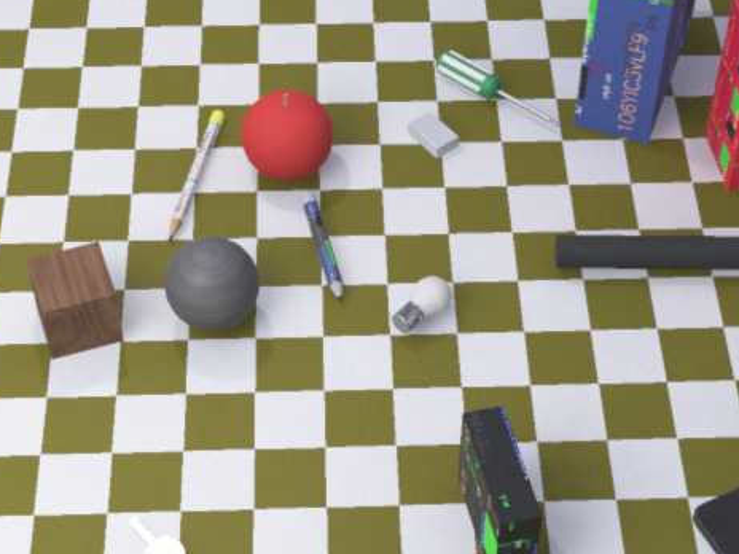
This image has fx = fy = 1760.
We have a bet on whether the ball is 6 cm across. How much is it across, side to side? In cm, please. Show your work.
Distance ≈ 122.1 cm
Edge pixels: (164, 284), (258, 284)
Apparent span = 258 - 164 = 94 px
Physical span = distance · apparent span / focal length = 122.1 · 94 / 1760 = 6.5 cm
